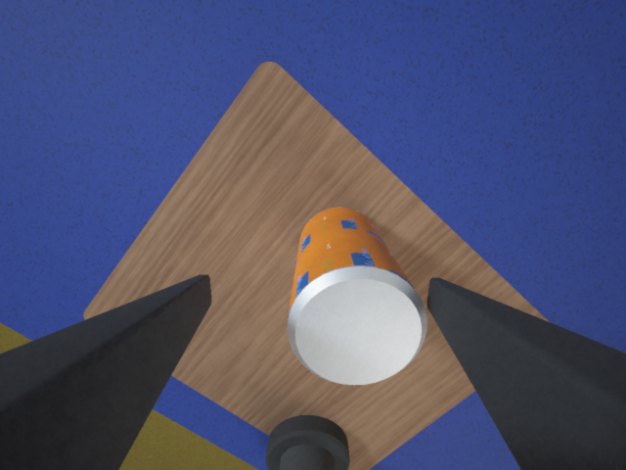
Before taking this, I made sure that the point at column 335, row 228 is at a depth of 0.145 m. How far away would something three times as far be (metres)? 0.435 m
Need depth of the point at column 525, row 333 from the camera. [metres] 0.062 m
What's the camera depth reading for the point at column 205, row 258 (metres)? 0.203 m
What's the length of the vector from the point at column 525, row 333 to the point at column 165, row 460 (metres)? 1.738 m
